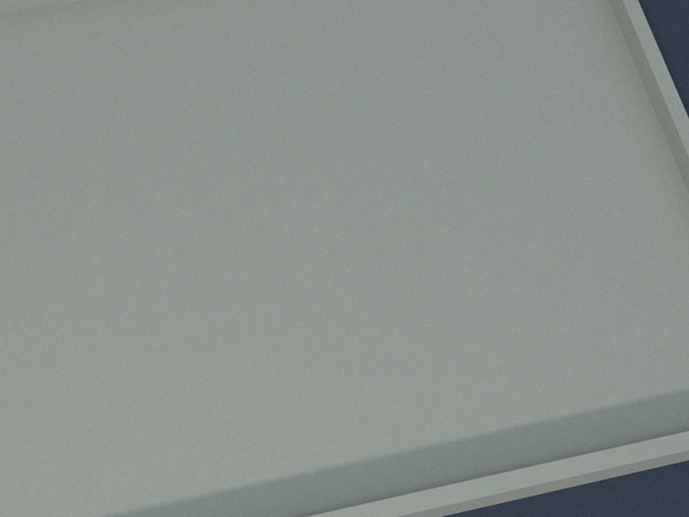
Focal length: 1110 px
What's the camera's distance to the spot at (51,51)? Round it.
The camera is 34 cm from the spot at (51,51).
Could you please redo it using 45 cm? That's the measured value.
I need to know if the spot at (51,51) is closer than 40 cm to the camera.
no
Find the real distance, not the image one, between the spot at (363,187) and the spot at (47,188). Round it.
12 cm
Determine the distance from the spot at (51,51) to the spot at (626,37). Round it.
It comes to 24 cm.
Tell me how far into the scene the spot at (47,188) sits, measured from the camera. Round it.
42 cm.
